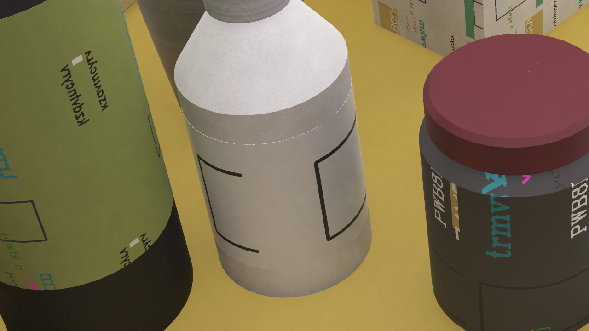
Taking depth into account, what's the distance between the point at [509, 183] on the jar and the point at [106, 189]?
approximately 5.2 in
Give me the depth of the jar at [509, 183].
approximately 14.7 in
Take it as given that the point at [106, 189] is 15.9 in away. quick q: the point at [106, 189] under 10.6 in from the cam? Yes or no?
no
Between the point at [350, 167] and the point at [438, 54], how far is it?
approximately 5.7 in
